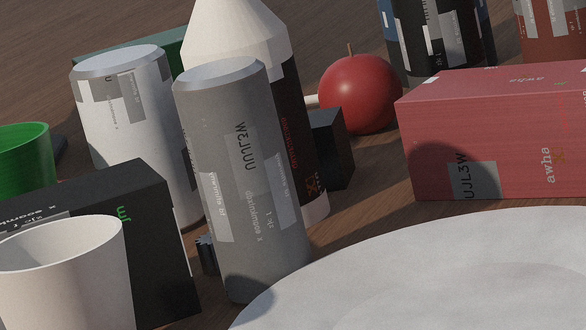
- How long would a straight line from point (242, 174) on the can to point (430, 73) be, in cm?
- I'd say 30.8 cm.
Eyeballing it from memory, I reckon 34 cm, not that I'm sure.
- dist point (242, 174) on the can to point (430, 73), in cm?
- approx 30.8 cm
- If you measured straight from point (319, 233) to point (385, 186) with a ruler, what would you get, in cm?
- Looks like 7.9 cm.
